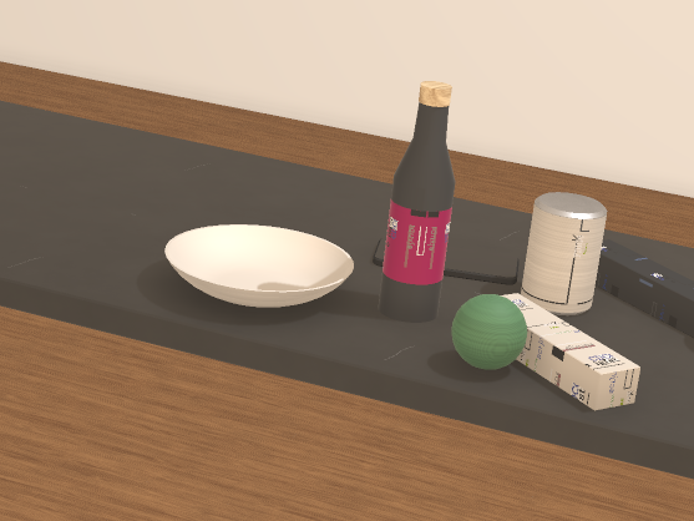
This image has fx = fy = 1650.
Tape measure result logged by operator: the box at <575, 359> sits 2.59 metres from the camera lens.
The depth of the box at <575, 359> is 2.59 metres.
